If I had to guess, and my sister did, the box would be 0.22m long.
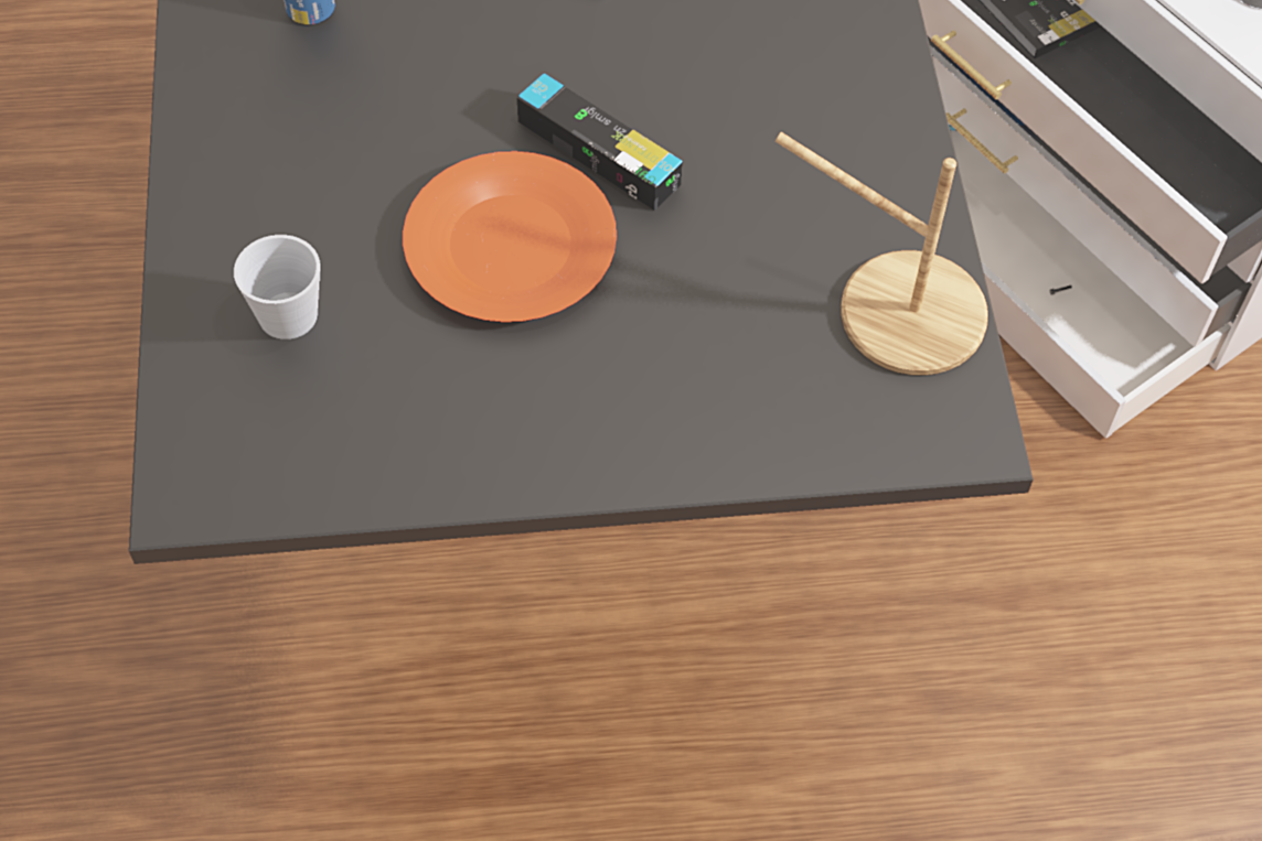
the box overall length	0.19m
